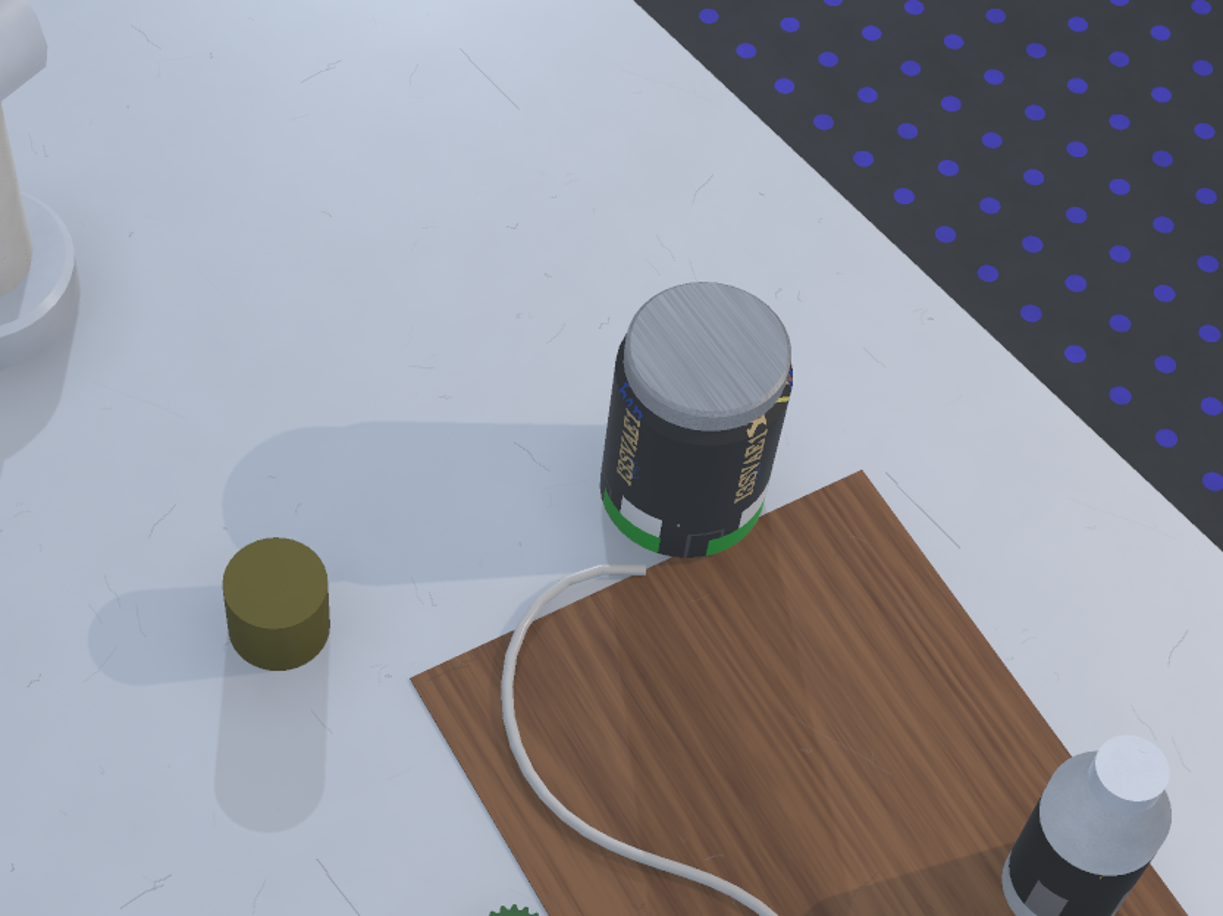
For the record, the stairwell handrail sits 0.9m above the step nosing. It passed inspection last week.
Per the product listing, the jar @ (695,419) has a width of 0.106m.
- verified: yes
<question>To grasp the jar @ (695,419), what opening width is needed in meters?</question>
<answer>0.106m</answer>
